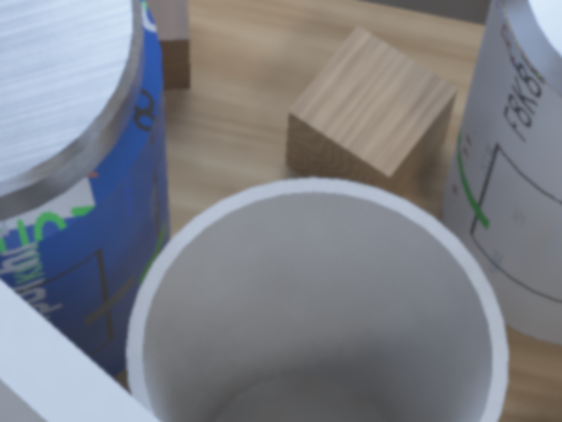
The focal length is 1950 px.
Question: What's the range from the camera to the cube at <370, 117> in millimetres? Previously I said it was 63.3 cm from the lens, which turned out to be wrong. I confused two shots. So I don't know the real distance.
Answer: 469 mm

